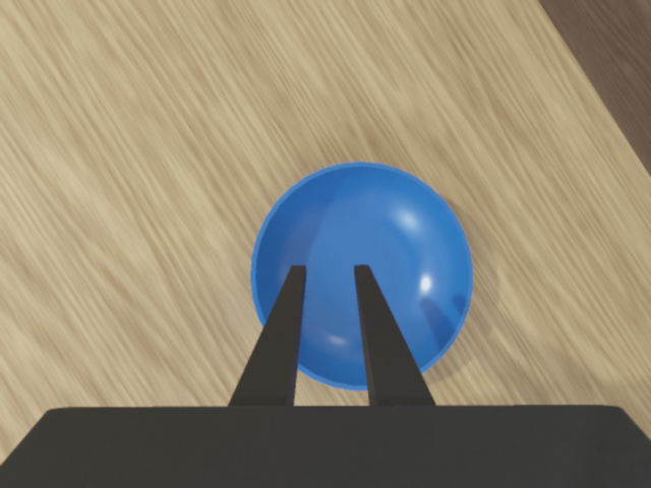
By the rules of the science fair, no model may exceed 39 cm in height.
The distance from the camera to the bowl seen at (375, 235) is 25.2 cm.
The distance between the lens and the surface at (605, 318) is 27.6 cm.
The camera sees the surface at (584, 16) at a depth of 121.5 cm.
